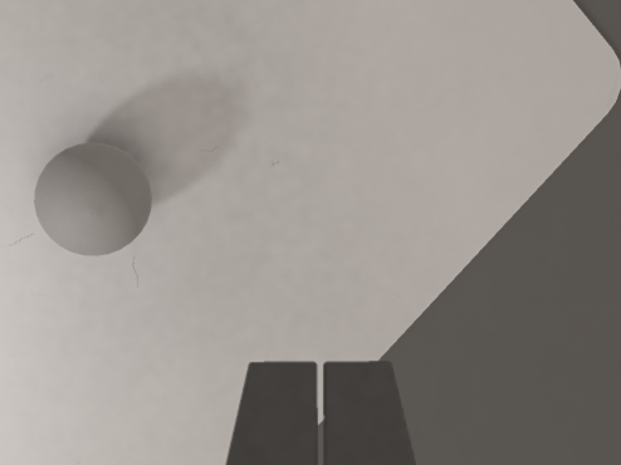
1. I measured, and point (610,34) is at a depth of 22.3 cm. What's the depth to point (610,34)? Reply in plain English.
22.3 cm from the camera.
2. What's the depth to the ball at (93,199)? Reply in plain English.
Depth: 17.5 cm.
